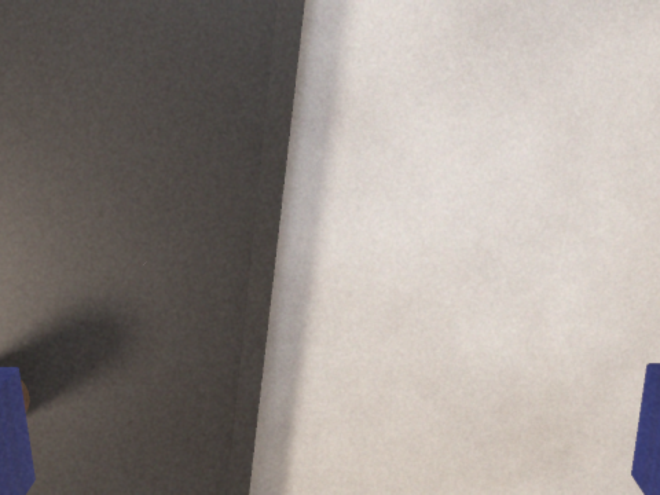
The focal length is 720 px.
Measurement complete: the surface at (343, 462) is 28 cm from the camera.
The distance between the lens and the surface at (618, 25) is 23.3 cm.
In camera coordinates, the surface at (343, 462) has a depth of 28 cm.
